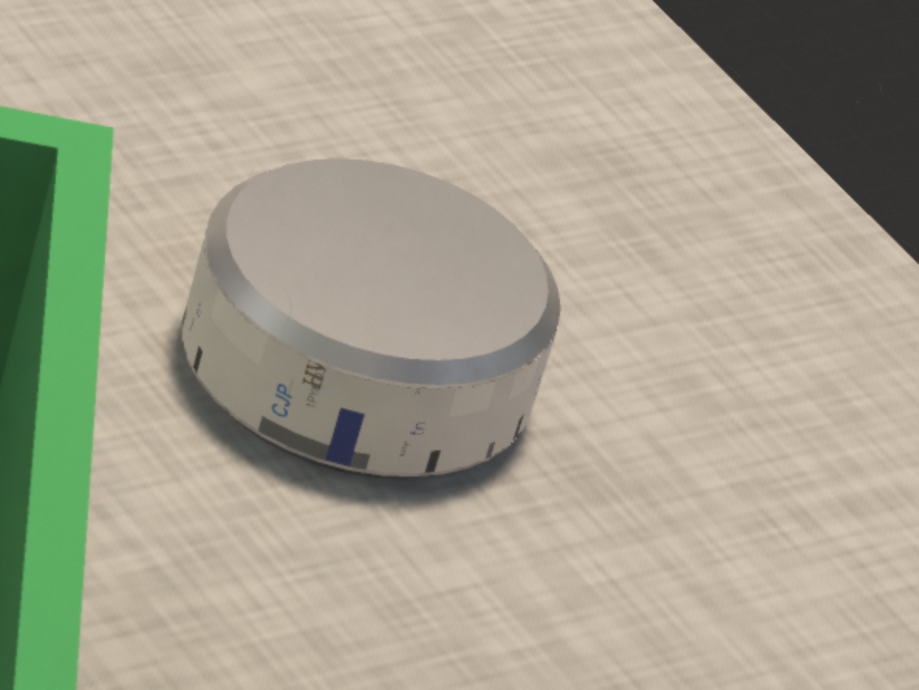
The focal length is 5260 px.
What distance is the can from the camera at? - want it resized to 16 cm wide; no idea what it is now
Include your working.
Actual size ~ 8.4 cm
Edges: (194, 271), (545, 366)
Size in pixels = sqrt((545 - 194)**2 + (366 - 271)**2) = 364 px
Depth = focal length * actual size / size in pixels = 5260 * 8.4 / 364 = 121.4 cm
